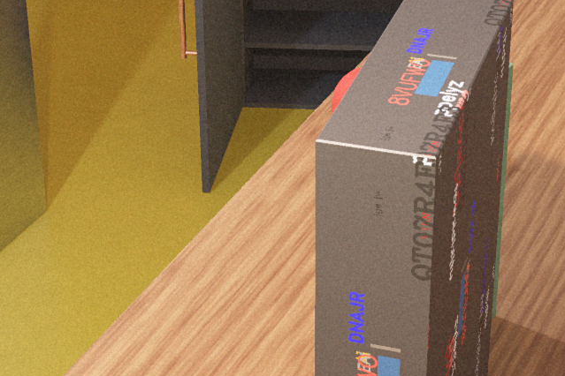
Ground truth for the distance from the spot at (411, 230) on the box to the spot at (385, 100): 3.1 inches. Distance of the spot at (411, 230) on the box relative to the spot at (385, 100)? 3.1 inches.
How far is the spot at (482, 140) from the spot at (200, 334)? 15 inches.
